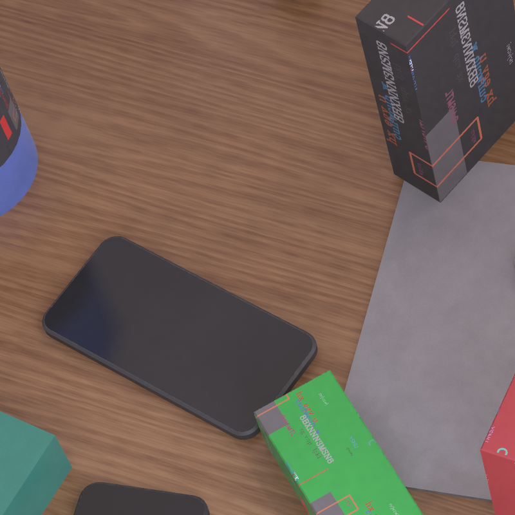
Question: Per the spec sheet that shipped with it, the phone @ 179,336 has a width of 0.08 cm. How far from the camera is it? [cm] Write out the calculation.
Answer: 0.08 cm can't be right, so I'll go by the picture.
Real size ≈ 7.9 cm
Edges: (149, 391), (209, 281)
Size in the image = √((209 - 149)² + (391 - 281)²) = 125 px
Focal length ≈ 2450 px
Depth = focal length · real size / size in the image = 2450 · 7.9 / 125 = 154.8 cm
